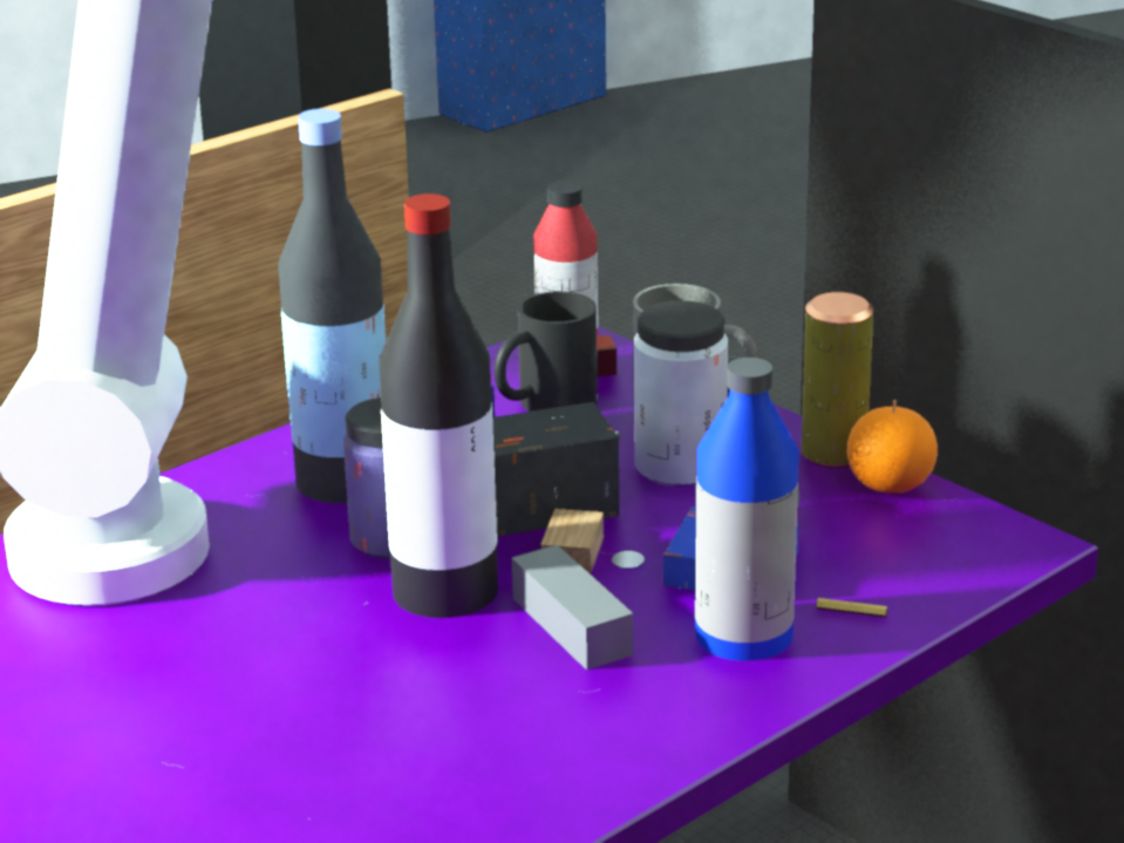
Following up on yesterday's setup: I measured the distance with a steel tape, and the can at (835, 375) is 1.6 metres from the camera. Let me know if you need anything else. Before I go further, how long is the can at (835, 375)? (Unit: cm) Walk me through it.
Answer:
Depth = 160.0 cm (as stated)
Edges: (833, 468), (840, 293)
Apparent size = sqrt((840 - 833)^2 + (468 - 293)^2) = 175 px
Focal length ≈ 2320 px
Physical size = depth * apparent size / focal length = 160.0 * 175 / 2320 = 12.1 cm
